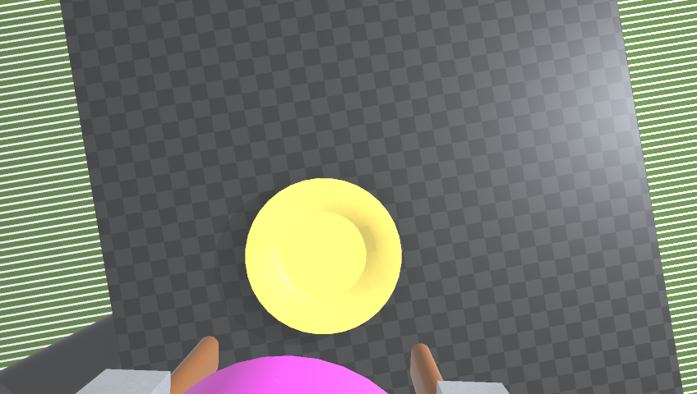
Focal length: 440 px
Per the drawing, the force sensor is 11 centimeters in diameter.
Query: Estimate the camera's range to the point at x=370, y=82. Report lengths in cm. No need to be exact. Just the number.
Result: 42
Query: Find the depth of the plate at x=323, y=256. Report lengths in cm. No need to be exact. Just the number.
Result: 41
